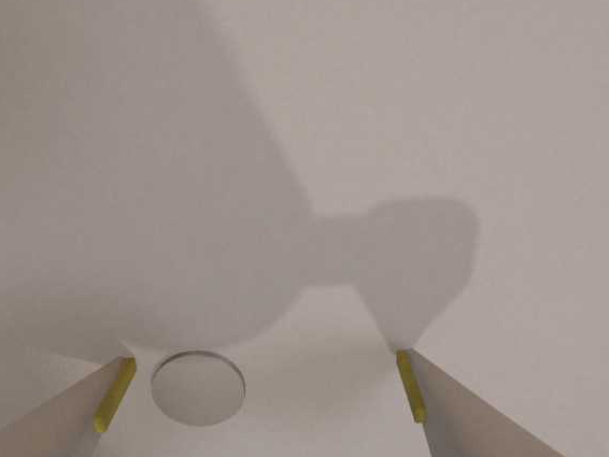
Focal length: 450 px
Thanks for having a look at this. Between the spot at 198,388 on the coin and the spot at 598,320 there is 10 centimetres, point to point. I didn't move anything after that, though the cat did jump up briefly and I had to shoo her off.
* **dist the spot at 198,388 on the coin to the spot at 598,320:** 10 centimetres
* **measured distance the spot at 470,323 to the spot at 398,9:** 7.3 centimetres
